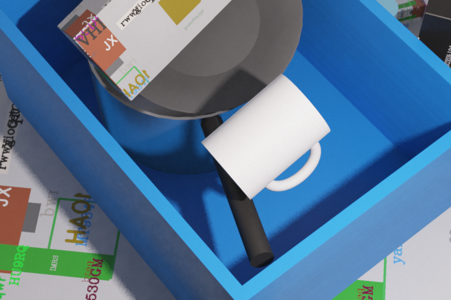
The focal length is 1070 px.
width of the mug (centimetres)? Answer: Edge to edge, the mug spans 9.2 cm.
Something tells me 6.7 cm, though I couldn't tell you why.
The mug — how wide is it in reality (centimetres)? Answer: The span of the mug from edge to edge is 9.2 cm.
